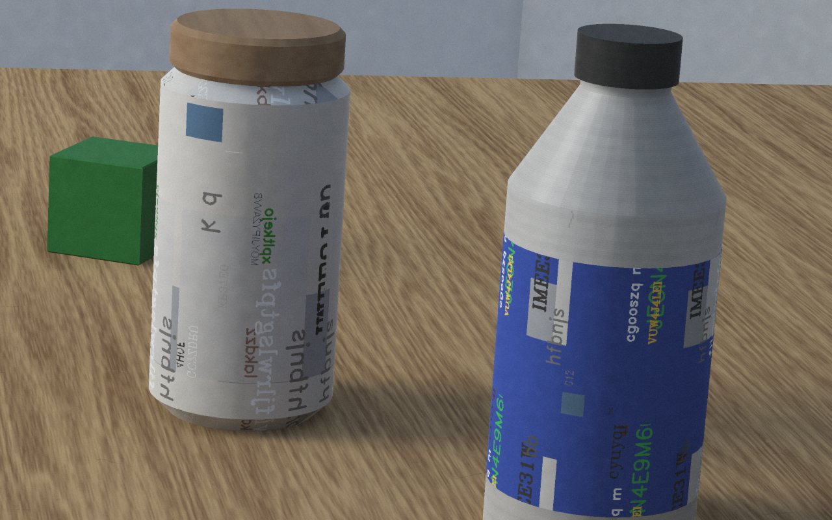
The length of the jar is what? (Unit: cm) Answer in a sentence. I'd put the jar at 13.6 centimeters.
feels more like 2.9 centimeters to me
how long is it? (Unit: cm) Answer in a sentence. That's around 13.6 centimeters.
